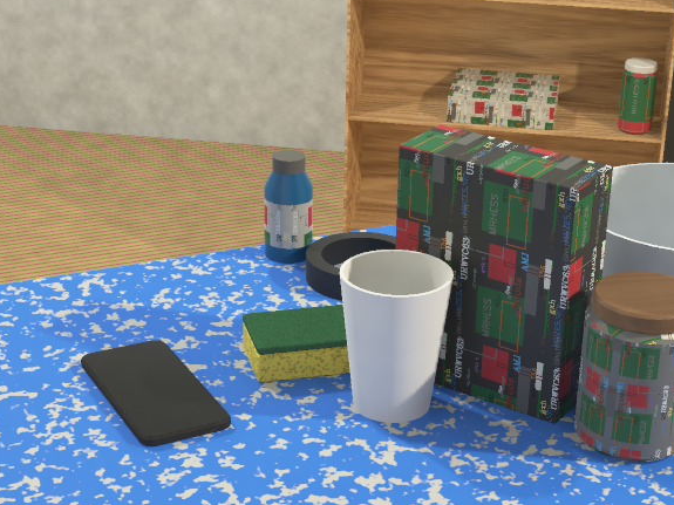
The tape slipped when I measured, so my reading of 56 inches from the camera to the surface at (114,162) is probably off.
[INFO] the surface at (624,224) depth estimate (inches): 54
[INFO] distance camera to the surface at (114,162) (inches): 166
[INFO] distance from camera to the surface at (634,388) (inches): 43
